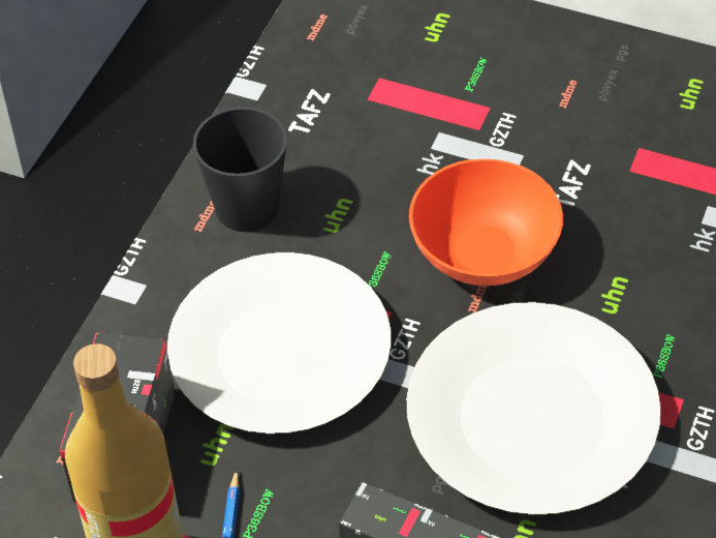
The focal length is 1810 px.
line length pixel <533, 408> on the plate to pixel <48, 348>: 135 cm
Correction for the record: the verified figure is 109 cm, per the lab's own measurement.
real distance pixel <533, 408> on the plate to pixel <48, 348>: 109 cm
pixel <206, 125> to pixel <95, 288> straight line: 97 cm
